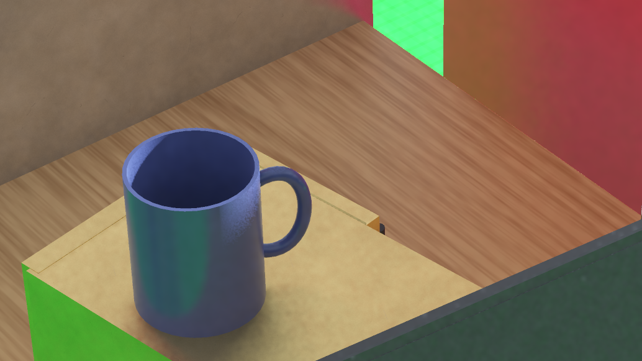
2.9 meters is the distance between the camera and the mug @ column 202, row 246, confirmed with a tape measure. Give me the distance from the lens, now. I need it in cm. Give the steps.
Distance from the camera ≈ 290.0 cm (from the question)
So the depth is 290.0 cm.
